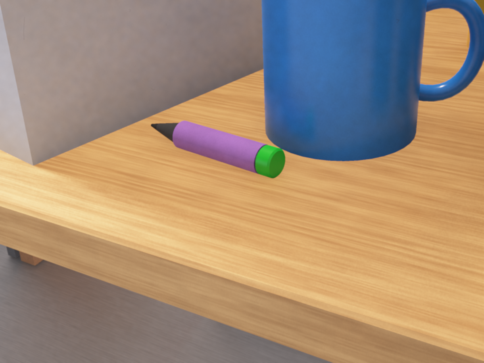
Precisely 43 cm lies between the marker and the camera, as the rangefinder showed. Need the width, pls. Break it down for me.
Depth ≈ 43.0 cm (as stated)
Endpoints: (213, 159), (222, 131)
Size in the image = √((222 - 213)² + (159 - 131)²) = 29 px
Focal length ≈ 700 px
Actual size = depth · size in the image / focal length = 43.0 · 29 / 700 = 1.8 cm
